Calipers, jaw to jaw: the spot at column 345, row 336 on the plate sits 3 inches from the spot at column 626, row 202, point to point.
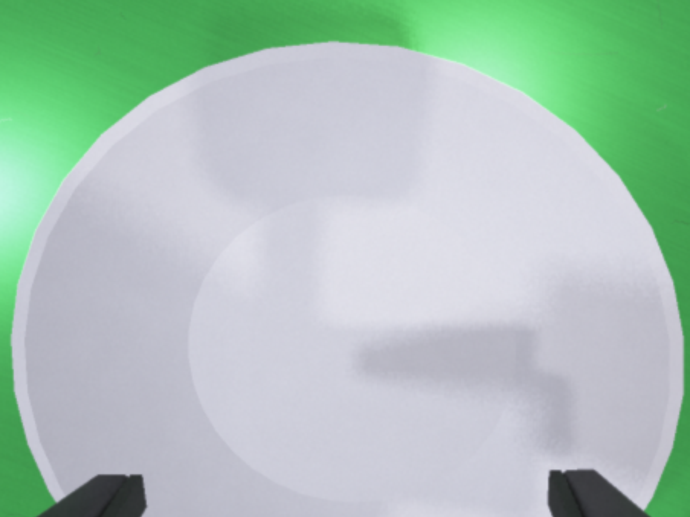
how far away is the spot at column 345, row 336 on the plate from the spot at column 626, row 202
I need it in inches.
3
